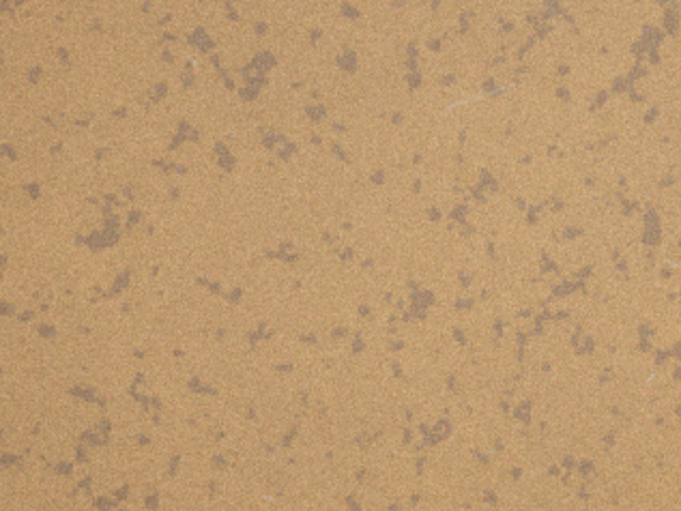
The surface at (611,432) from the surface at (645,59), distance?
80 millimetres.
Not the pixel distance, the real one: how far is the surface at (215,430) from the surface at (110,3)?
82 millimetres.
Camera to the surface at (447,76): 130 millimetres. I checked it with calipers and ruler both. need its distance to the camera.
130 millimetres.
